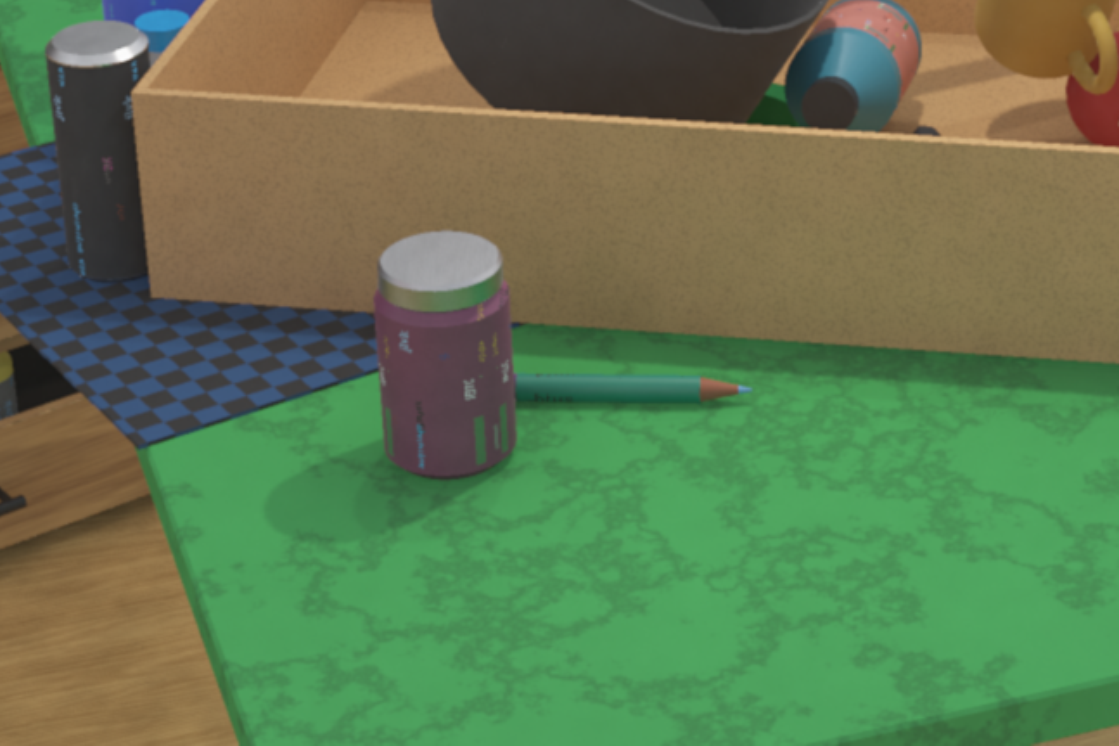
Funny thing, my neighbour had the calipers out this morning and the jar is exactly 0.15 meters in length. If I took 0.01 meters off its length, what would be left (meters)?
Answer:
0.14 meters.
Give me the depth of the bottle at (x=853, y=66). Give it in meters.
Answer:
2.44 meters.
